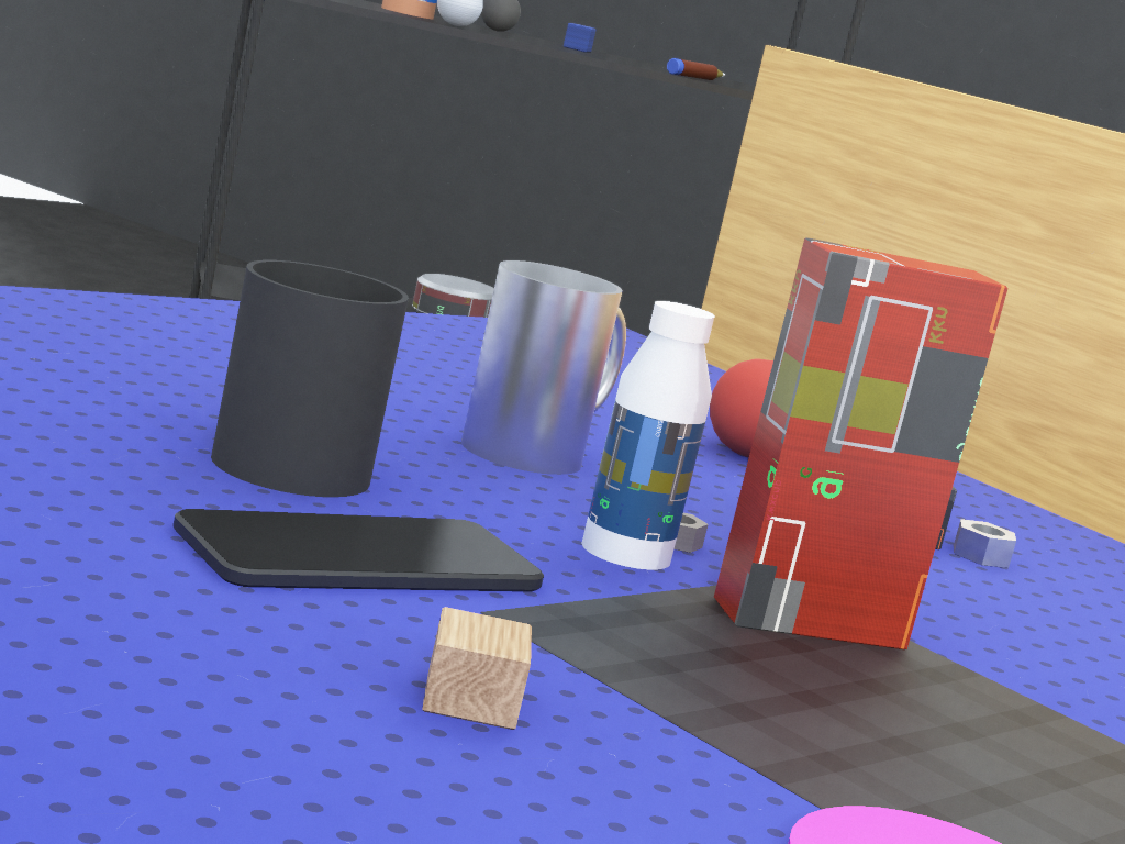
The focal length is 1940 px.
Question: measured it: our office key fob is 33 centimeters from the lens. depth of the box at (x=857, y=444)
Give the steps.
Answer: Real span ~ 9.5 cm
Edges: (758, 423), (955, 473)
Span in the image = sqrt((955 - 758)**2 + (473 - 423)**2) = 203 px
Distance from the camera = focal length * real span / span in the image = 1940 * 9.5 / 203 = 90.8 cm
